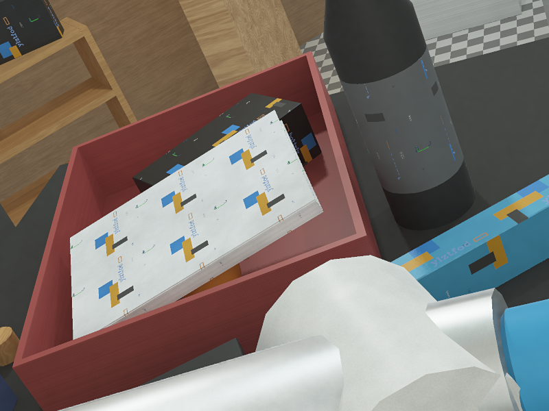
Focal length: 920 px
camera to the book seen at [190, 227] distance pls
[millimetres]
It's about 793 mm away.

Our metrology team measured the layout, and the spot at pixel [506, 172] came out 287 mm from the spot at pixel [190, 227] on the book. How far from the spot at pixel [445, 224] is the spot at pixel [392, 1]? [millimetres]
It comes to 202 mm.

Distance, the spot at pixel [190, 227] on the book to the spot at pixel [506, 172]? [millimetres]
I get 287 mm.

